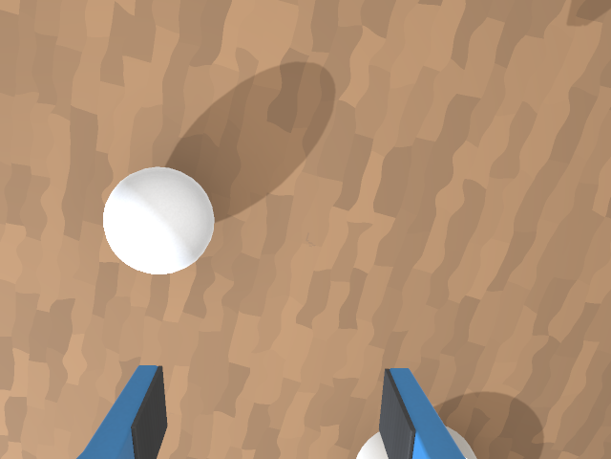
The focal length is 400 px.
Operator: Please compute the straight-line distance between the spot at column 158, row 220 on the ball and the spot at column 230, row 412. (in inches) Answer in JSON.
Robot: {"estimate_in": 4.8}
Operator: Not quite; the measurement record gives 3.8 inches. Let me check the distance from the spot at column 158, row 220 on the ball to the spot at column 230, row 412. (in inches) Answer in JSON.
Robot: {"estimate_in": 3.8}
